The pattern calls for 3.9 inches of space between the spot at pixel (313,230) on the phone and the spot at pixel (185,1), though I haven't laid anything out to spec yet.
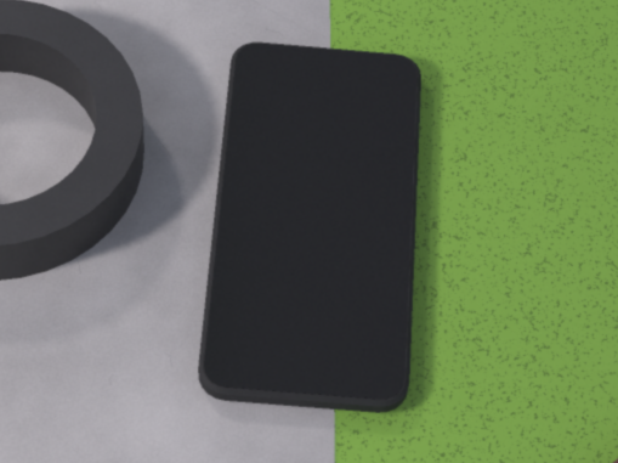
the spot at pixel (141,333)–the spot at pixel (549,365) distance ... 5.7 inches
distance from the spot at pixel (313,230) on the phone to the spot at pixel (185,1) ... 4.8 inches
